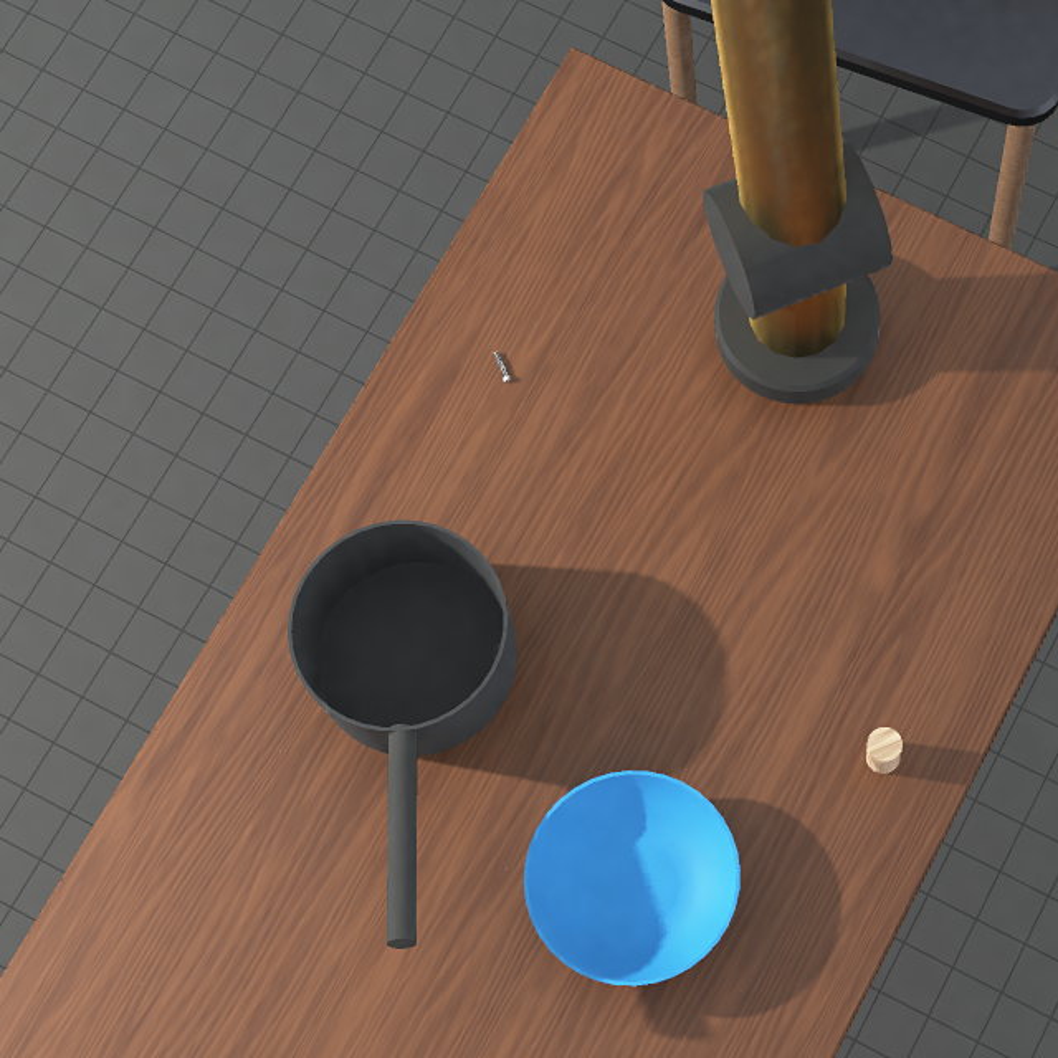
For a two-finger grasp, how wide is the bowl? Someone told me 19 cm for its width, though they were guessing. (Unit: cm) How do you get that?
Depth ≈ 188.5 cm
Opposite edges: (524, 877), (739, 877)
Span in pixels = 739 − 524 = 215 px
Focal length ≈ 2440 px
True span = depth × span in pixels / focal length = 188.5 × 215 / 2440 = 16.6 cm
